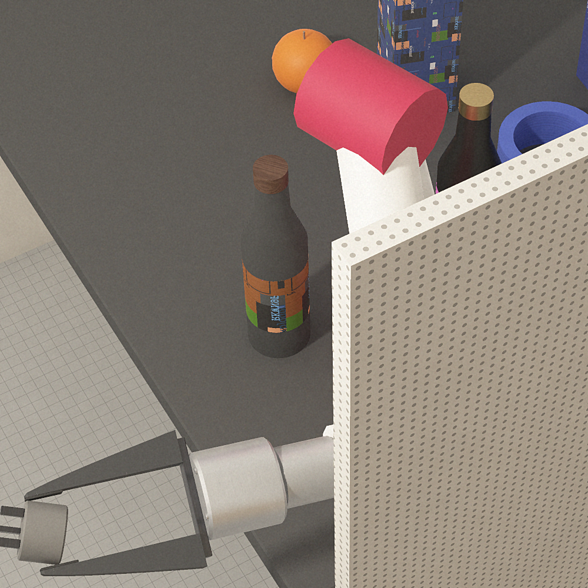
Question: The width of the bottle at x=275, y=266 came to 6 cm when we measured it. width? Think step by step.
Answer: Physical size = 6.0 cm (given)
Answer: 6.0 cm
